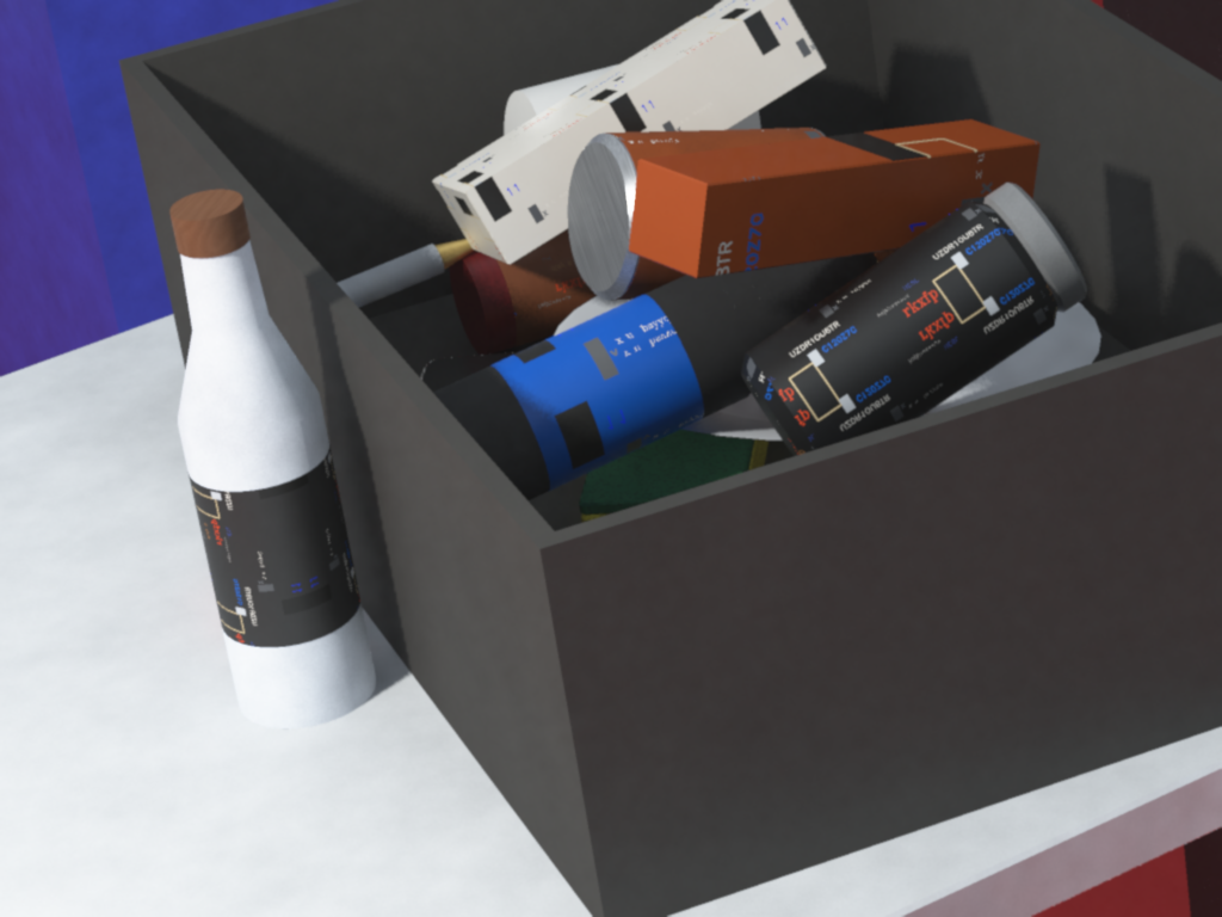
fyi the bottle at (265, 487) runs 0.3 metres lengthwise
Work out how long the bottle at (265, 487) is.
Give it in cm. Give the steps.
True span ≈ 30.0 cm (from the question)
So the length is 30.0 cm.
